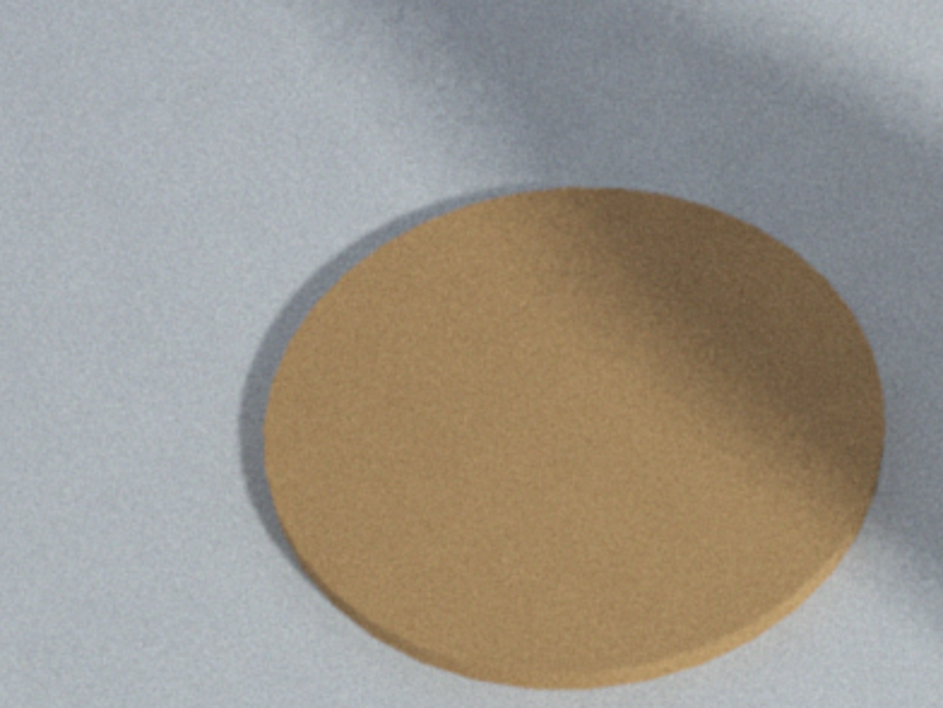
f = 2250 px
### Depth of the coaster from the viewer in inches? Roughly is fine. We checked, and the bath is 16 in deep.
12 in

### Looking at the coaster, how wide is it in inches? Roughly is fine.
3 in

